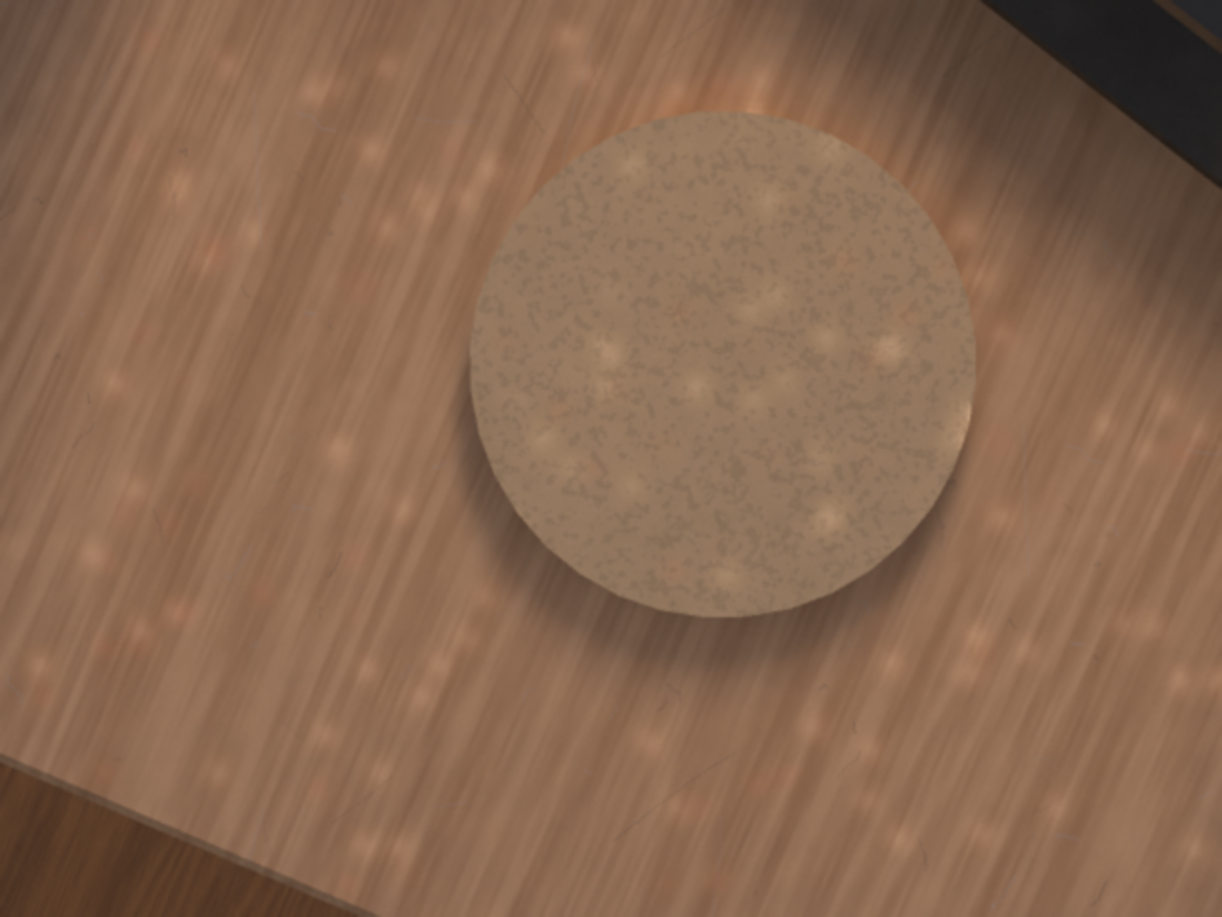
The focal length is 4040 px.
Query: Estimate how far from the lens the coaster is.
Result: Approximately 77.4 centimetres.
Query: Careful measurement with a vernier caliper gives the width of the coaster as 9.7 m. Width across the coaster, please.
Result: About 9.7 centimetres, going by the photo. Is 9.7 m a typo?
